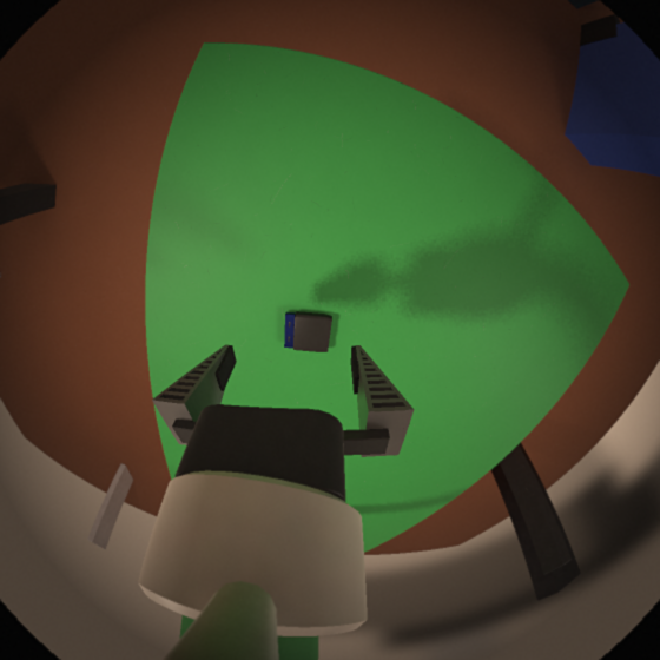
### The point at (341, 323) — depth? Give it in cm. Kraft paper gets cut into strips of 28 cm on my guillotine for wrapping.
It's roughly 23.7 cm from the lens.

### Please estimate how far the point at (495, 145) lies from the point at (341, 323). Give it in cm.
My estimate is 21.4 cm.

